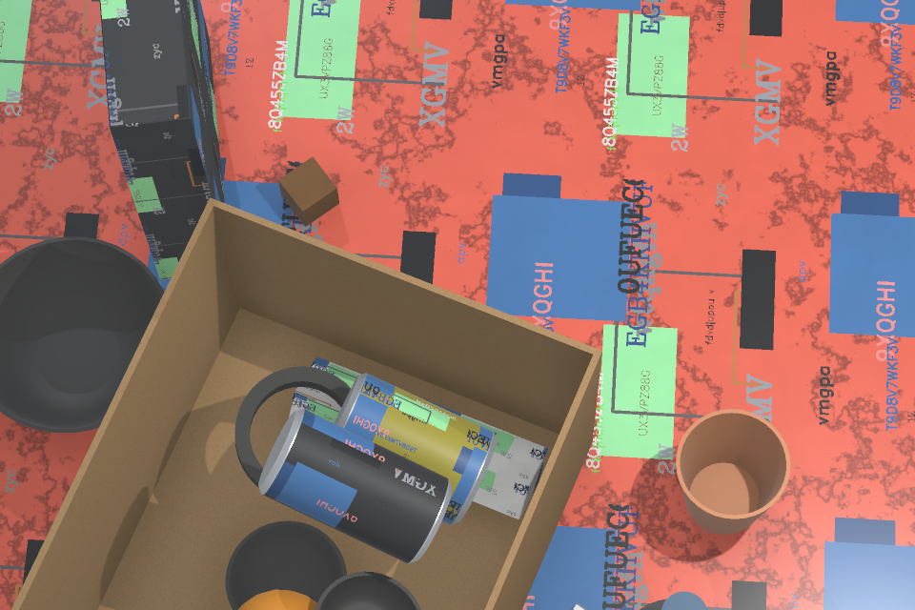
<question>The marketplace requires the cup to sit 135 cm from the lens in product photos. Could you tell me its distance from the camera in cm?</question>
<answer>roughly 214 cm</answer>
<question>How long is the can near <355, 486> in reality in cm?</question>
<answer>roughly 13 cm</answer>
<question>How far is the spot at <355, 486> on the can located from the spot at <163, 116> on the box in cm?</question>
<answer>roughly 29 cm</answer>
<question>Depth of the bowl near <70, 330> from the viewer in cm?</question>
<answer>roughly 218 cm</answer>
